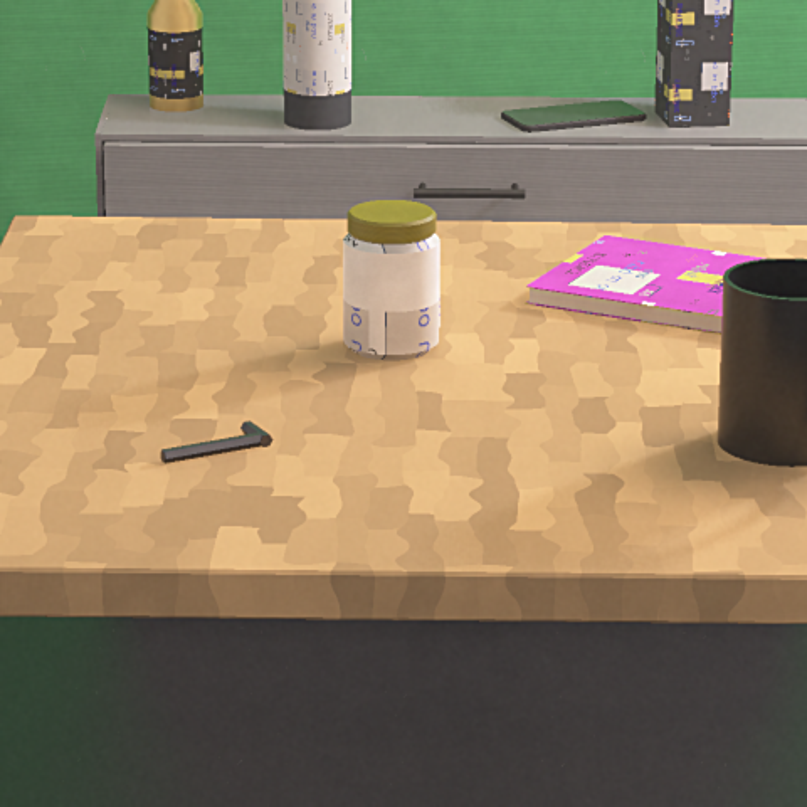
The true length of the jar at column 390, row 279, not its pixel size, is 0.11 metres.
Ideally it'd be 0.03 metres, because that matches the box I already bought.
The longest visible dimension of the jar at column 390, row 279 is 0.11 metres.
